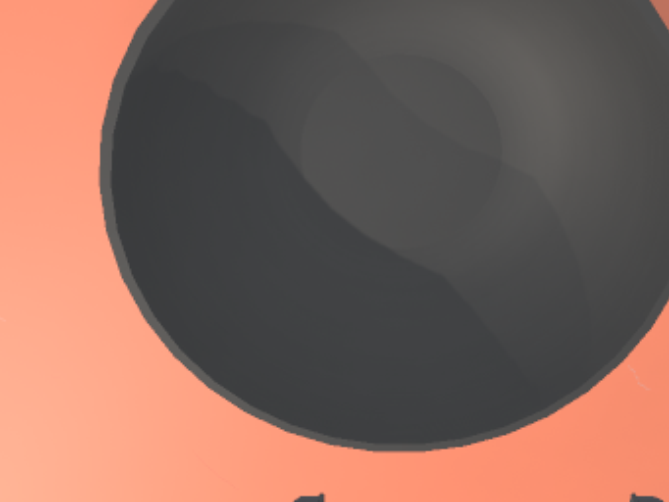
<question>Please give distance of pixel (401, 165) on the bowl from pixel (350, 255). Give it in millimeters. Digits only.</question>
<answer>35</answer>
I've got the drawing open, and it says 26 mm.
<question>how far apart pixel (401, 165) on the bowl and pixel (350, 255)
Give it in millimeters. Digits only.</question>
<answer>26</answer>
